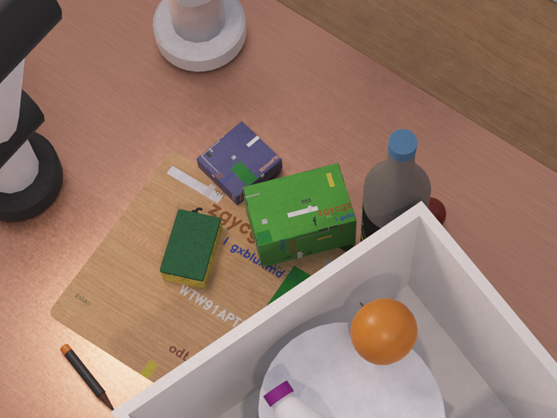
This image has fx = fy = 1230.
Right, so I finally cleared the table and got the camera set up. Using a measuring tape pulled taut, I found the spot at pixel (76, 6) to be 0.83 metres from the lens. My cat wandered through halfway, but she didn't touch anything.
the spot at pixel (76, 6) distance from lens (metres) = 0.83
